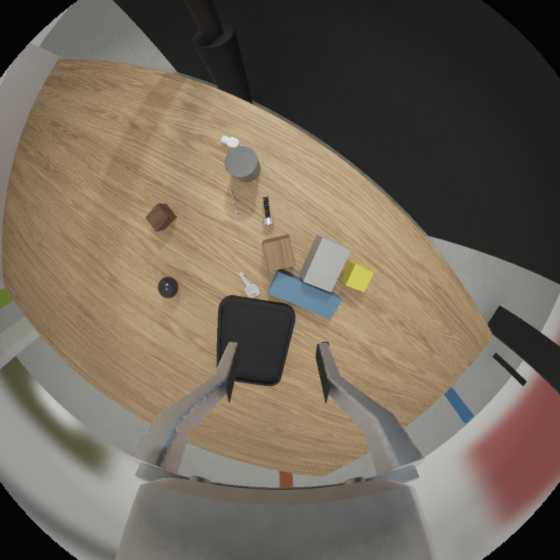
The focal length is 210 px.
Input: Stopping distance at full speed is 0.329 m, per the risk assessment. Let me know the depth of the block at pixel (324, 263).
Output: 0.341 m
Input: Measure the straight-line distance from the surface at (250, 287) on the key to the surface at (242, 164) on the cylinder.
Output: 0.22 m
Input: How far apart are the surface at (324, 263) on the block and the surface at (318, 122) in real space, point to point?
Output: 0.815 m
